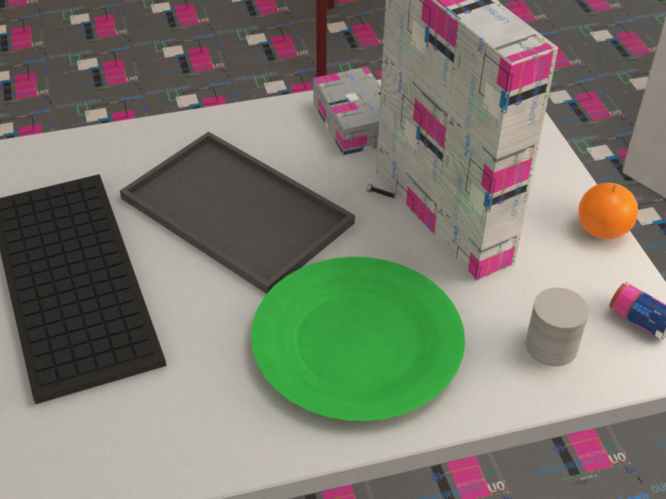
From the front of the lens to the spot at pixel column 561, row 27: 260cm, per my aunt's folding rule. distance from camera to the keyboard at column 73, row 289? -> 92.7cm
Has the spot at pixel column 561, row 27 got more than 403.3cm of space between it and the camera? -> nope
